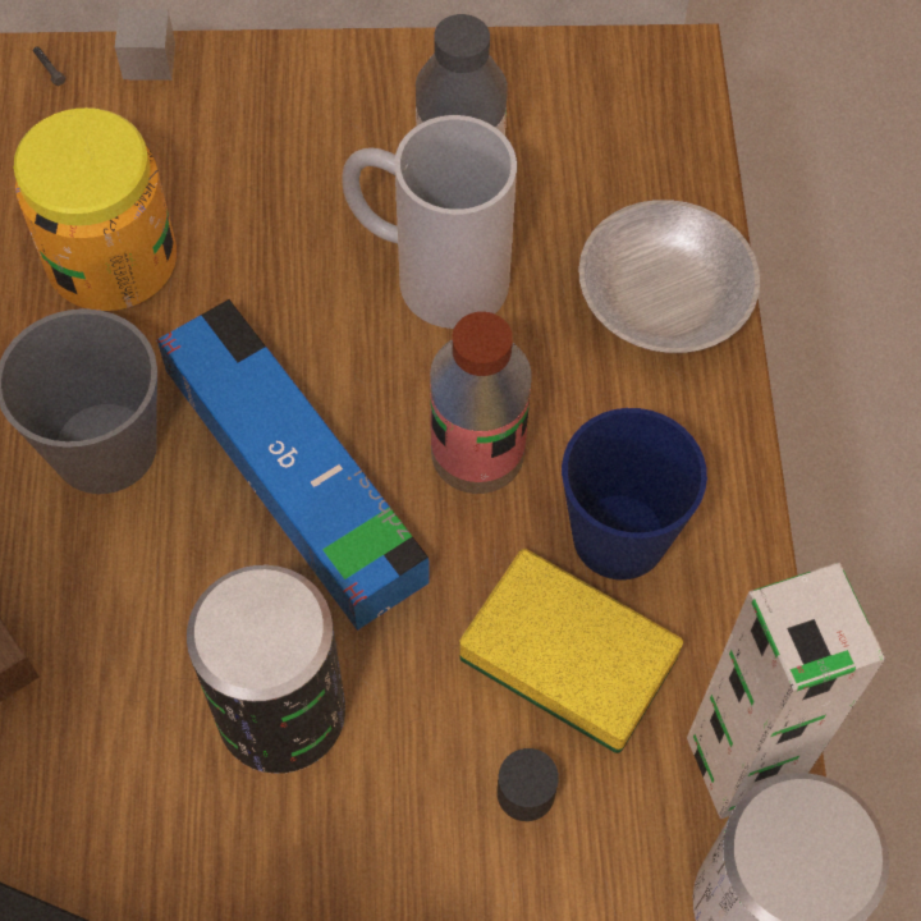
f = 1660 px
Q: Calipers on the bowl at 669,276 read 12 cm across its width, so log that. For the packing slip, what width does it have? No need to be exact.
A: 12 cm
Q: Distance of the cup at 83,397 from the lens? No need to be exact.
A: 106 cm
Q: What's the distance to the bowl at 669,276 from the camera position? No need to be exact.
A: 113 cm
